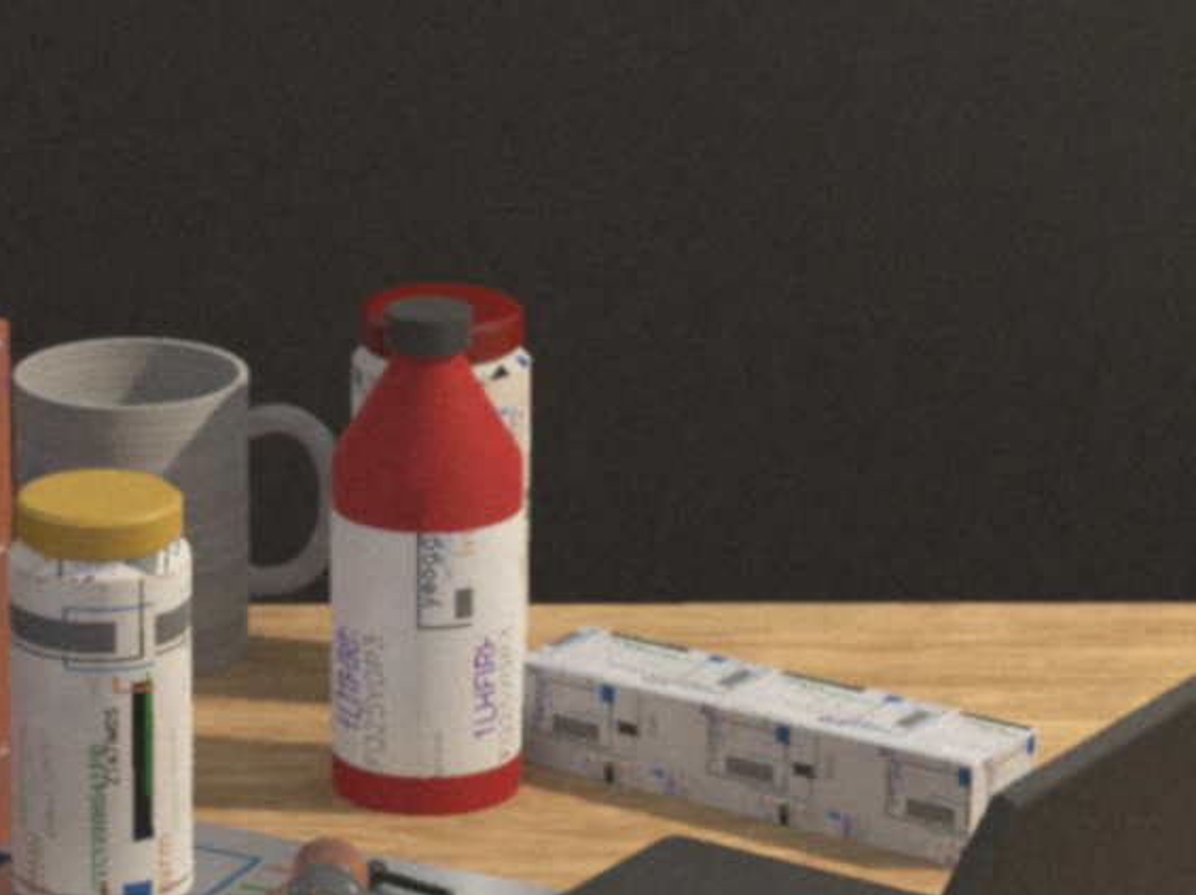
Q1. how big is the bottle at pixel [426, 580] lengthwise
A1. 0.6 feet

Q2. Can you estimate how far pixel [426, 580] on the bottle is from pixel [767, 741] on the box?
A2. 0.4 feet

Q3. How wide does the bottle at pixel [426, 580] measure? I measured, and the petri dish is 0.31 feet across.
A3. 0.2 feet

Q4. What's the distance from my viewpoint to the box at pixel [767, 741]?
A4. 7.5 feet

